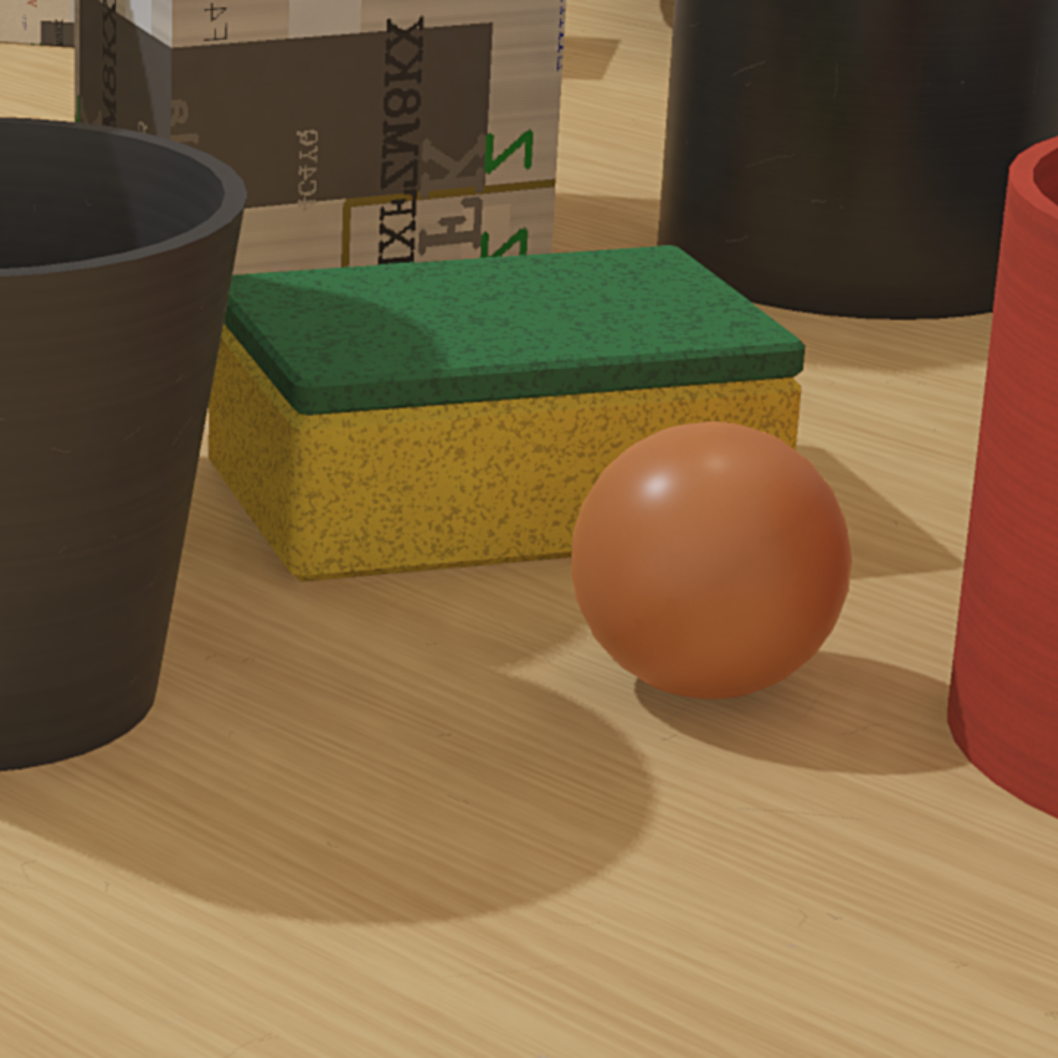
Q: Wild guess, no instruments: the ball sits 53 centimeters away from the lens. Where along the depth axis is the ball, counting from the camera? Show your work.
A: Real span ≈ 3.9 cm
Endpoints: (587, 622), (835, 498)
Apparent span = sqrt((835 - 587)^2 + (622 - 498)^2) = 277 px
Focal length ≈ 3070 px
Distance = focal length * real span / apparent span = 3070 * 3.9 / 277 = 43.2 cm
